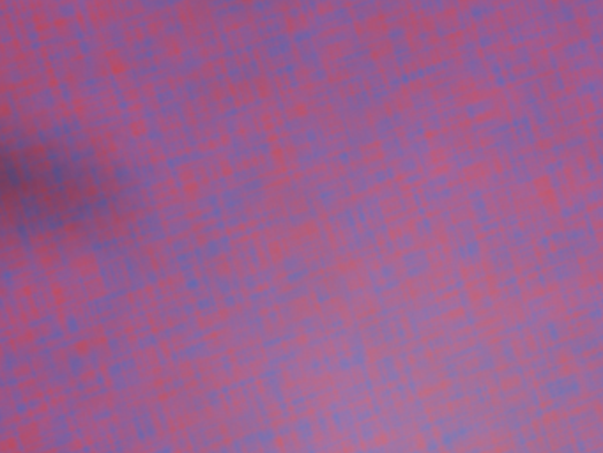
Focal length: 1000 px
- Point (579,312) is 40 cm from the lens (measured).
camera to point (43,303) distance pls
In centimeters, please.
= 36.2
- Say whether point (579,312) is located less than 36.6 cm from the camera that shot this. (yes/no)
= no
